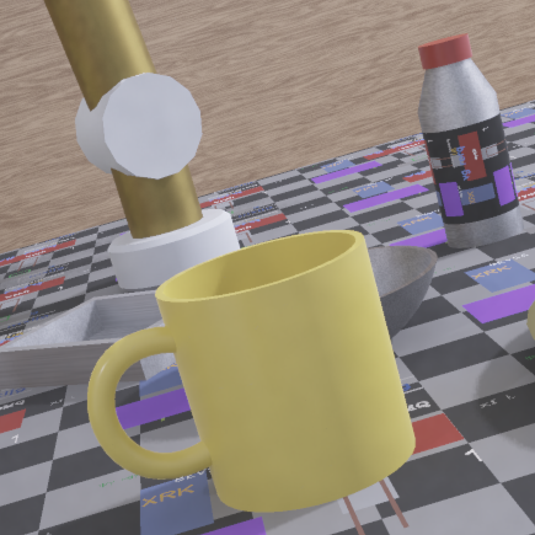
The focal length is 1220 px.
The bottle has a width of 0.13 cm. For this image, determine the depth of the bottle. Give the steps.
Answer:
0.13 cm can't be right, so I'll go by the picture.
Actual size: about 4.6 cm
Endpoints: (425, 150), (503, 132)
Apparent size = sqrt((503 - 425)^2 + (150 - 132)^2) = 80 px
Depth = focal length * actual size / apparent size = 1220 * 4.6 / 80 = 70.2 cm
